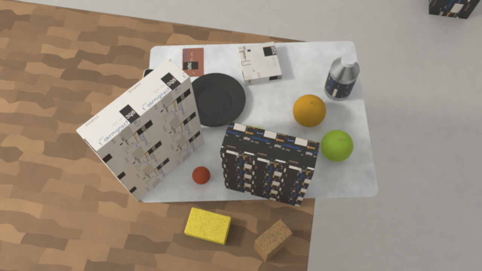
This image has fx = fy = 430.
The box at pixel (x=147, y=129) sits 74.1 centimetres from the camera.
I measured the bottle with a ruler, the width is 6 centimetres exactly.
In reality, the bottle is 6 centimetres wide.
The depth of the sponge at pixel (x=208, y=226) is 86 centimetres.
